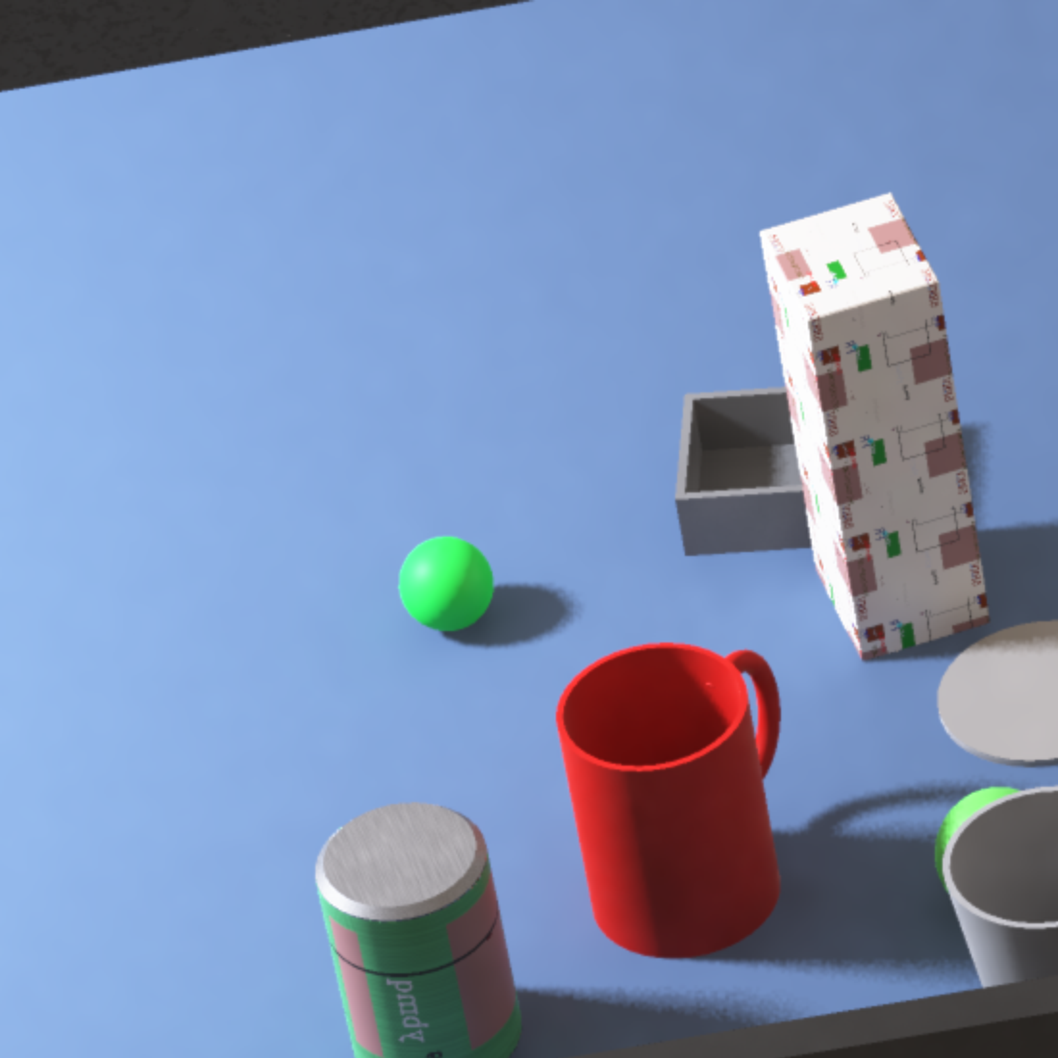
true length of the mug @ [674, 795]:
14 cm
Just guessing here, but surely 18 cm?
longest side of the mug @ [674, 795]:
14 cm
